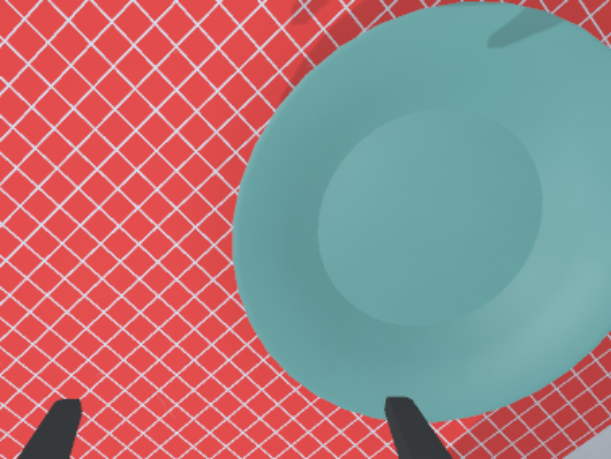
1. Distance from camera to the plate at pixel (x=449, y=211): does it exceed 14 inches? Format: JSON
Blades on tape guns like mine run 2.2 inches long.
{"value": false}
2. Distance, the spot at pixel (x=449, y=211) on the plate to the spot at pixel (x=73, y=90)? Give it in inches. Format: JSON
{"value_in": 6.3}
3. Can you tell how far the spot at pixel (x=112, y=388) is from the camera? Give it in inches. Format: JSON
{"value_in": 8.9}
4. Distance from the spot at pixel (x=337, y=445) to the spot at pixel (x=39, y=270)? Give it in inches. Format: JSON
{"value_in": 6.5}
